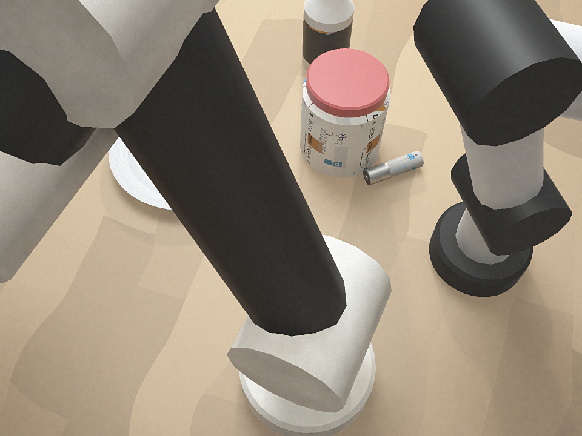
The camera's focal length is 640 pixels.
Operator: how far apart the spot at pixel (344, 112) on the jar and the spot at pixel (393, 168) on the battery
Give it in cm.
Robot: roughly 11 cm
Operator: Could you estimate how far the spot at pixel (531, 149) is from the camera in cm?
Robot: roughly 44.6 cm
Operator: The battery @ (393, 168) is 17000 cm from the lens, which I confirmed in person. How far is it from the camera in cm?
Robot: Roughly 69 cm. The 17000 cm figure must have the wrong number or unit.
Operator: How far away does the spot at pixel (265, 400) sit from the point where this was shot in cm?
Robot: roughly 54.1 cm
